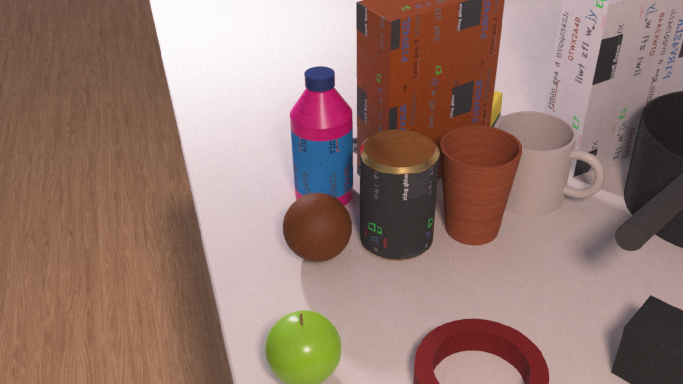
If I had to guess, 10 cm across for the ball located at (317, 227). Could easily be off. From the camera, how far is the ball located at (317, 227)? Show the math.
Actual span ≈ 6.4 cm
Endpoints: (283, 227), (351, 227)
Apparent span = 351 - 283 = 68 px
Focal length ≈ 730 px
Distance from the camera = focal length × actual span / apparent span = 730 × 6.4 / 68 = 68.7 cm
